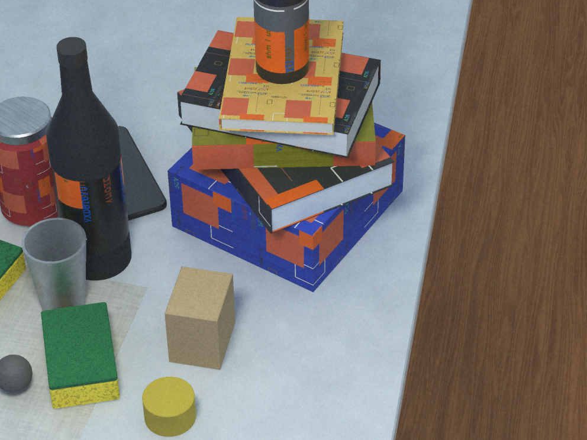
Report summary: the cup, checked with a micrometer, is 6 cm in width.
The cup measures 6 cm across.
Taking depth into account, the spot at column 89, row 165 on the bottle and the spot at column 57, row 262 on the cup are 11 cm apart.
